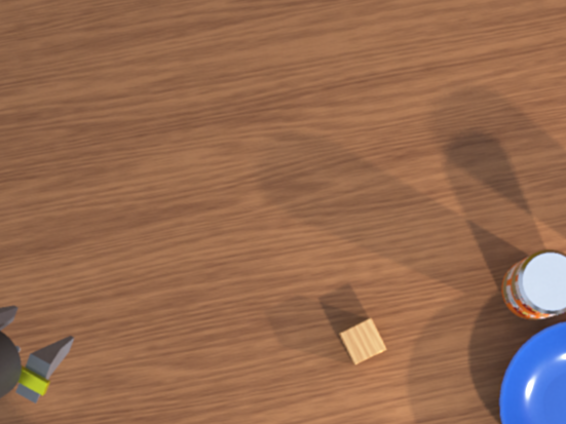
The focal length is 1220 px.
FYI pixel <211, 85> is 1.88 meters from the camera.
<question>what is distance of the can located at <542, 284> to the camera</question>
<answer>Approximately 1.66 meters</answer>
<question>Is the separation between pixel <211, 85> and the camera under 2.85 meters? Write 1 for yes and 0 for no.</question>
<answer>1</answer>
